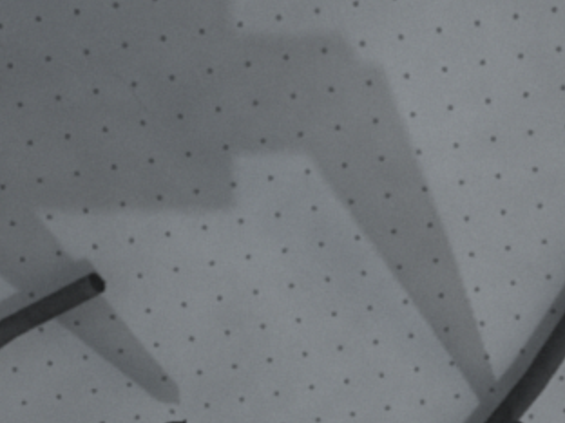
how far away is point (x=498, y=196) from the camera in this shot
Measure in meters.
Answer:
0.124 meters
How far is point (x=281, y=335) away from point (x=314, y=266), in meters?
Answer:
0.021 meters
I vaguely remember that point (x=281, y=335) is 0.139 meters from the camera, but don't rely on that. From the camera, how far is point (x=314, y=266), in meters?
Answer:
0.133 meters
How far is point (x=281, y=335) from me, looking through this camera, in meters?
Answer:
0.137 meters
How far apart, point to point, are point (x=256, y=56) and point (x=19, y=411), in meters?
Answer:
0.118 meters
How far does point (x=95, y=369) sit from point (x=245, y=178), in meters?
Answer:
0.068 meters
